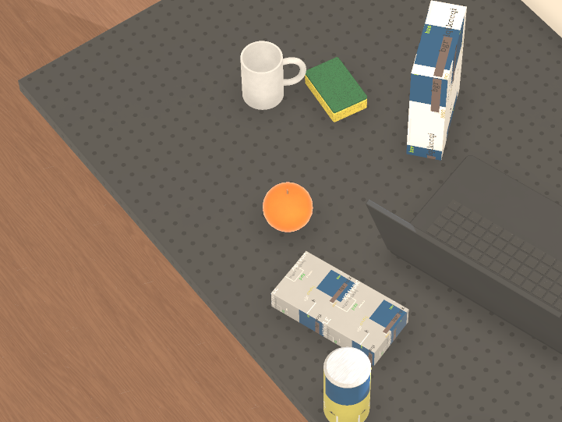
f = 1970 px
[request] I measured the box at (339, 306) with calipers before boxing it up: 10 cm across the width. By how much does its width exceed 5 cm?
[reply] 5 cm
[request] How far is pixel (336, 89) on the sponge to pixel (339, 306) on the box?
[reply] about 42 cm
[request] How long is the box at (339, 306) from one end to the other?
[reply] about 19 cm
